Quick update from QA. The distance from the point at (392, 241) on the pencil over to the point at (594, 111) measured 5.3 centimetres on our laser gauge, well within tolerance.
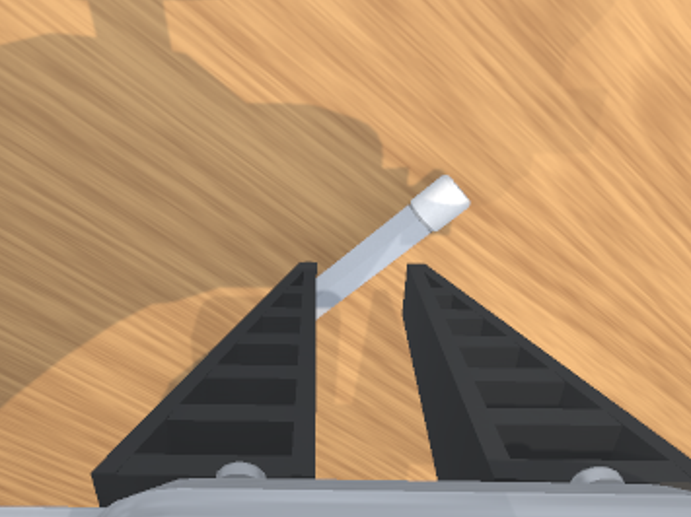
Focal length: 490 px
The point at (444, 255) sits 12.8 centimetres from the camera.
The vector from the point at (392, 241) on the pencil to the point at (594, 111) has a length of 5.3 centimetres.
